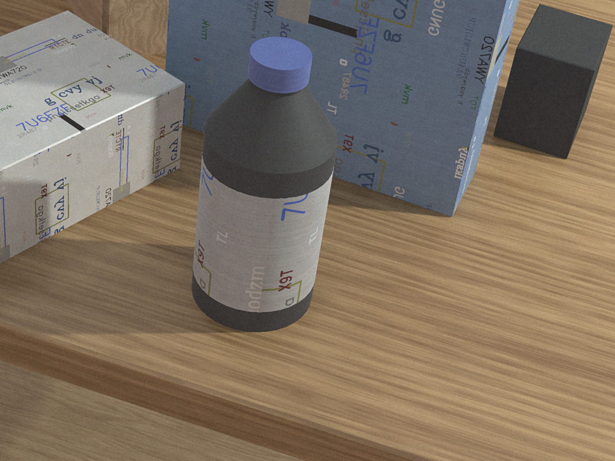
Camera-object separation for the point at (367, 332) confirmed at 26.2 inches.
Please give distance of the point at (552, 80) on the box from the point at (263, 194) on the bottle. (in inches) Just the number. 10.8
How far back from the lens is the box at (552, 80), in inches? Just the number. 31
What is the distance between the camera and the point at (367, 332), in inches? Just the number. 26.2
